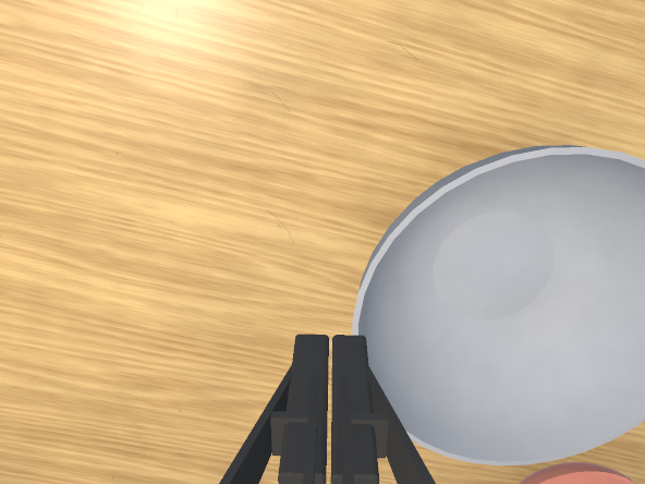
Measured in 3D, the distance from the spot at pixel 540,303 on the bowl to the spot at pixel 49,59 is 30.5 cm.
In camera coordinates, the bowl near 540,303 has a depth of 31.8 cm.
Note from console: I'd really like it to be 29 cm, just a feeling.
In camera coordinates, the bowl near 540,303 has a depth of 31.8 cm.
